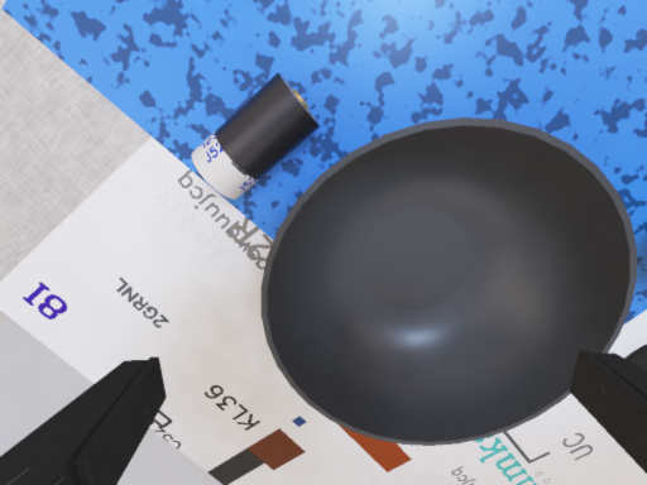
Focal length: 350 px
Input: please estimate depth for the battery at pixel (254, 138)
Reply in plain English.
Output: I'd say 17 cm.
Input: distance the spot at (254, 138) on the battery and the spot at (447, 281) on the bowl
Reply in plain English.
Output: roughly 14.8 cm
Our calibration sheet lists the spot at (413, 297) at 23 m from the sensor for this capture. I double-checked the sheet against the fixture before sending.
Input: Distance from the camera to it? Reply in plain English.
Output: 23 m can't be right. It looks like about 23.2 cm.
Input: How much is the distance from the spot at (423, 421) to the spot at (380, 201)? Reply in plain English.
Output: roughly 13.3 cm
